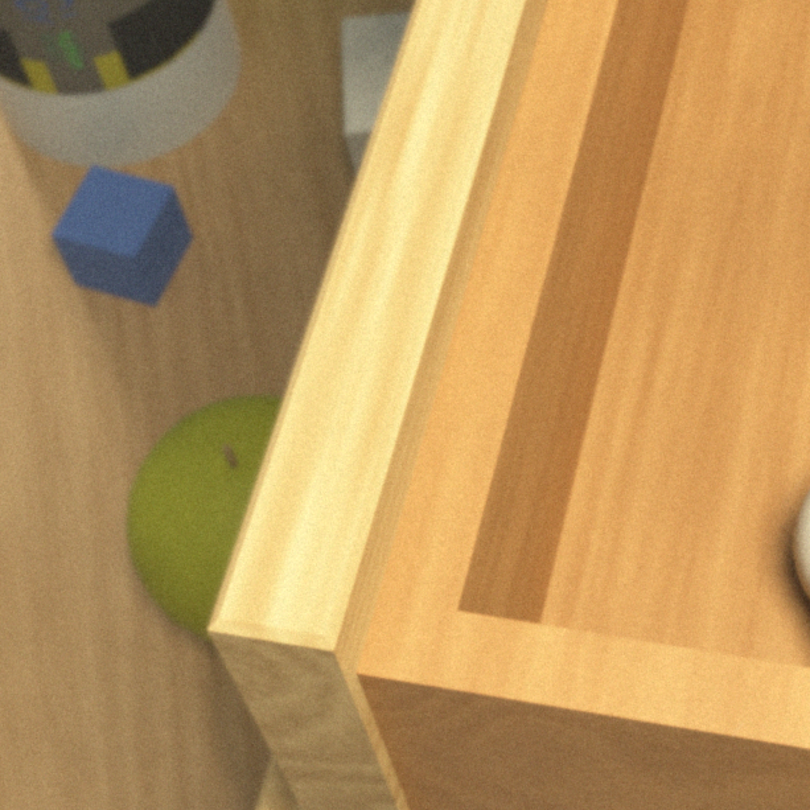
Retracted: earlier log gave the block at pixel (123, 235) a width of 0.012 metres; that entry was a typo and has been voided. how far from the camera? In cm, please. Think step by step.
Physical size ~ 4.1 cm
Endpoints: (61, 218), (184, 252)
Apparent size = sqrt((184 - 61)**2 + (252 - 218)**2) = 128 px
Focal length ~ 2030 px
Distance = focal length * physical size / apparent size = 2030 * 4.1 / 128 = 65.0 cm
